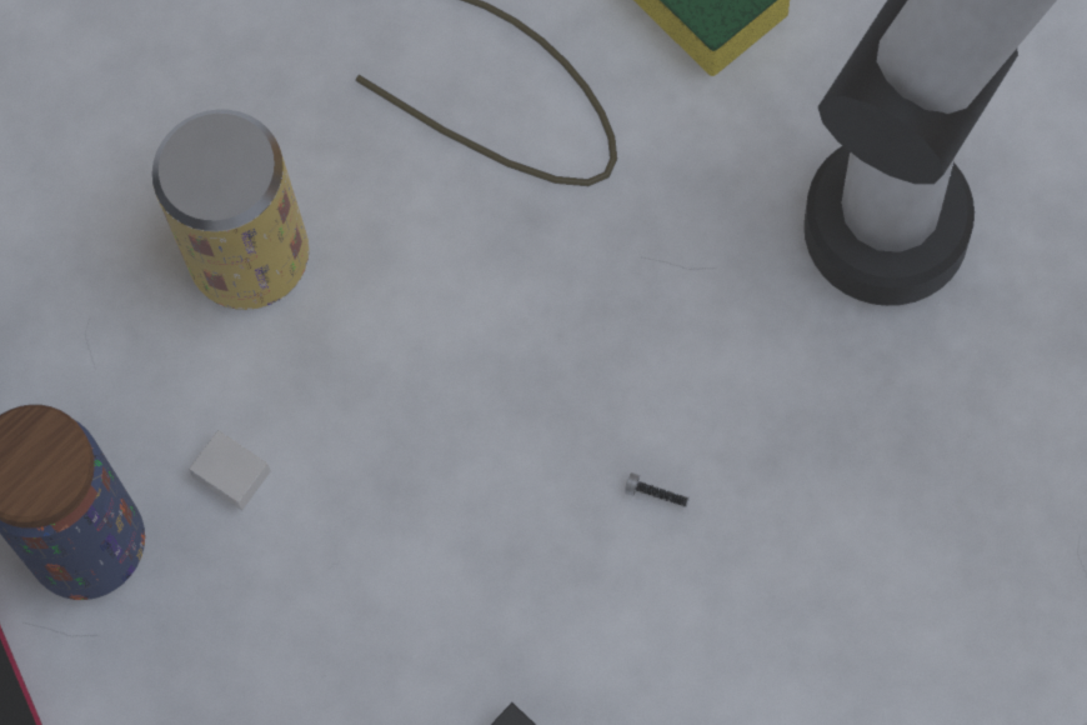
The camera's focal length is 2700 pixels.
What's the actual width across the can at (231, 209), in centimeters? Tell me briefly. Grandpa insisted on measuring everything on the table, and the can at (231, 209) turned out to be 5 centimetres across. The span of the can at (231, 209) from edge to edge is 5 centimetres.
